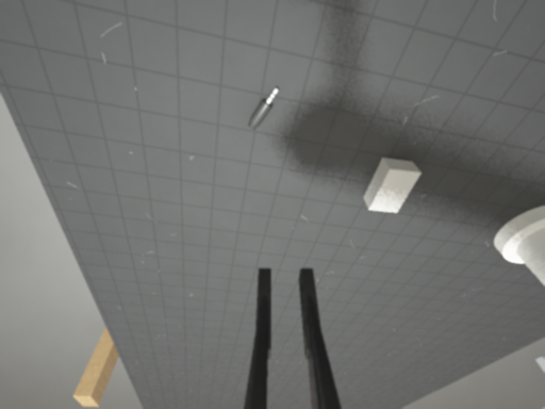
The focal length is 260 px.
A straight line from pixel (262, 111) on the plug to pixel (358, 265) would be 10.5 inches long.
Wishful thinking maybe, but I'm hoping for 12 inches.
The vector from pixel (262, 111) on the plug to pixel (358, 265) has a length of 10.5 inches.
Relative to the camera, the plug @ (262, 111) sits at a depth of 8.6 inches.
